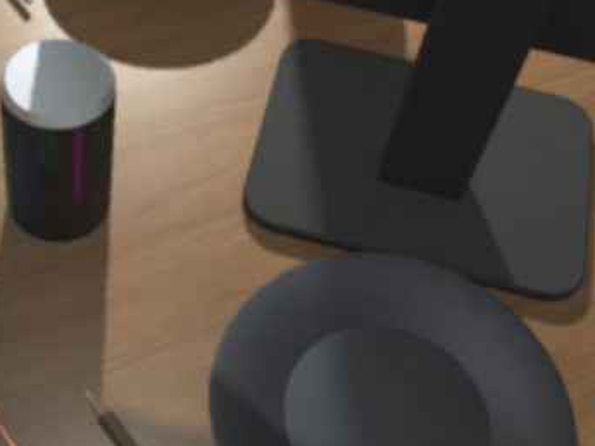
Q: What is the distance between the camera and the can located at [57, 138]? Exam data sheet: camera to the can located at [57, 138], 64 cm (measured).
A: The z-distance from the camera to the can located at [57, 138] is 64 cm.
